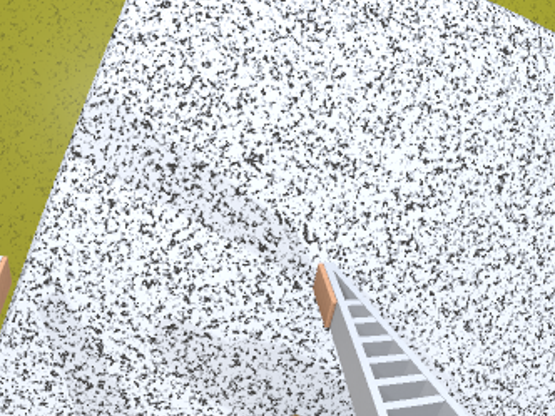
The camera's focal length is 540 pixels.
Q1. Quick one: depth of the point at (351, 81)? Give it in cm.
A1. Depth: 15.8 cm.

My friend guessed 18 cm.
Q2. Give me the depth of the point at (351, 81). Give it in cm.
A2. About 15.8 cm from the camera.

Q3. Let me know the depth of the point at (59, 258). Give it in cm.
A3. Looks like 14.9 cm.

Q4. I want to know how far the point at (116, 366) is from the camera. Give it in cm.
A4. Looks like 15.2 cm.

